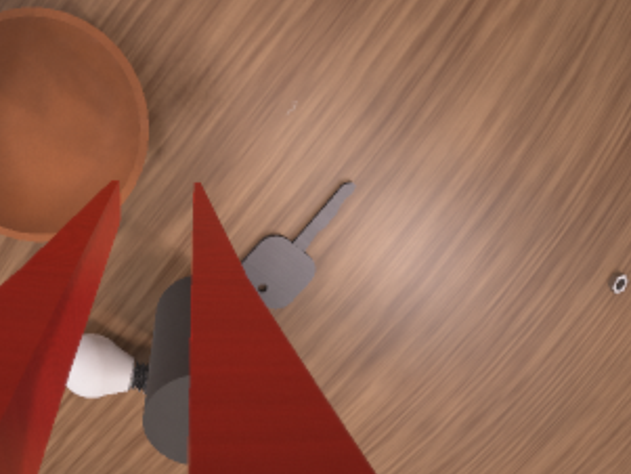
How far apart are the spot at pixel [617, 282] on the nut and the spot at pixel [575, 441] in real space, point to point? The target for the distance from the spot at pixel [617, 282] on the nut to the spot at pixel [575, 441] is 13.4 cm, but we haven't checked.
11.3 cm

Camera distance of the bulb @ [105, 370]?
19.8 cm

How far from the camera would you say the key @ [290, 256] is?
21.9 cm

